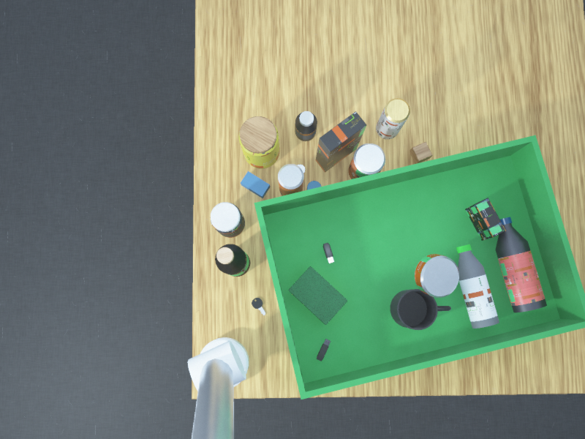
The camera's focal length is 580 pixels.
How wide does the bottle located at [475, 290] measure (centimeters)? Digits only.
5.7

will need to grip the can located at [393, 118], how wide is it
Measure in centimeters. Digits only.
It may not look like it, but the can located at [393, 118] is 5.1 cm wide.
5.1

